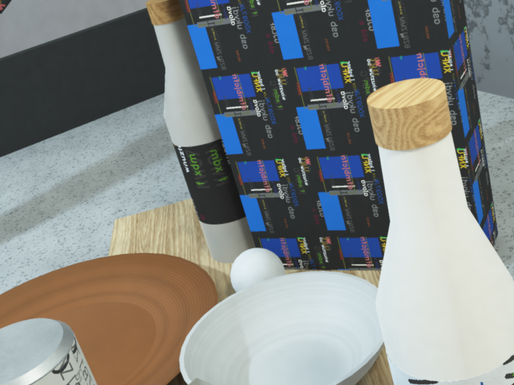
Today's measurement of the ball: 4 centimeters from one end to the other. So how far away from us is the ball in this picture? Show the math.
Actual size = 4.0 cm (as stated)
Opposite edges: (231, 275), (278, 257)
Apparent size = √((278 - 231)² + (275 - 257)²) = 50 px
Focal length ≈ 790 px
Depth = focal length · actual size / apparent size = 790 · 4.0 / 50 = 63.2 cm
